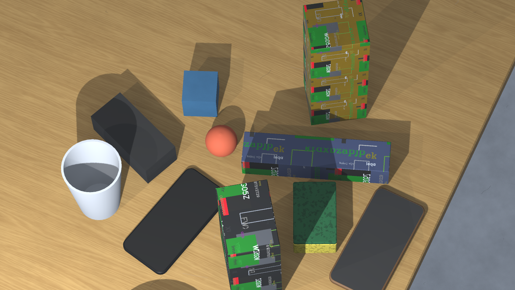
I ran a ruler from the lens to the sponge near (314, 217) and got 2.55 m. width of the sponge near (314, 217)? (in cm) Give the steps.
Depth ≈ 255.0 cm (given)
Edges: (293, 217), (336, 217)
Size in the image = 336 − 293 = 43 px
Focal length ≈ 1970 px
Physical size = depth × size in the image / focal length = 255.0 × 43 / 1970 = 5.6 cm
